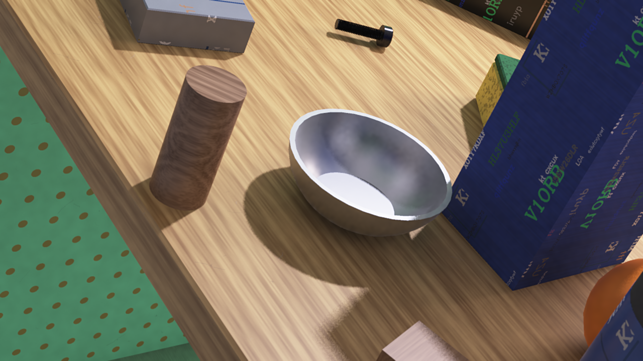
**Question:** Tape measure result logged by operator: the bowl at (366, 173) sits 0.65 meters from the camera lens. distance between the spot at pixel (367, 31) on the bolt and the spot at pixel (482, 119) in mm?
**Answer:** 103 millimetres

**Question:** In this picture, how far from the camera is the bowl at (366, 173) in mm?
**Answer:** I'll go with the given 650 millimetres.

